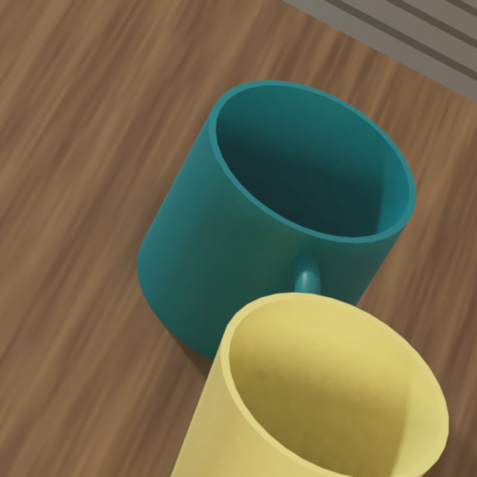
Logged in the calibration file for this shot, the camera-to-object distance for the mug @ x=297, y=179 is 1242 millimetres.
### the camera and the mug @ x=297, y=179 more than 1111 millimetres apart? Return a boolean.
true

